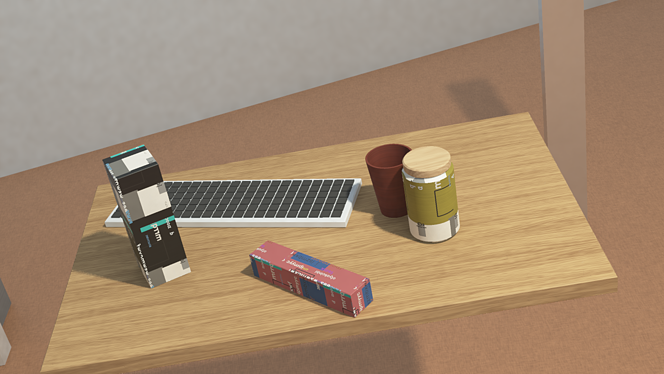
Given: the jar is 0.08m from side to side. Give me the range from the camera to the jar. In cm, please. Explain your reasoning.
Physical size = 8.0 cm (from the question)
Edge pixels: (405, 197), (456, 190)
Apparent size = sqrt((456 - 405)**2 + (197 - 190)**2) = 51 px
Focal length ~ 910 px
Depth = focal length * physical size / apparent size = 910 * 8.0 / 51 = 142.7 cm
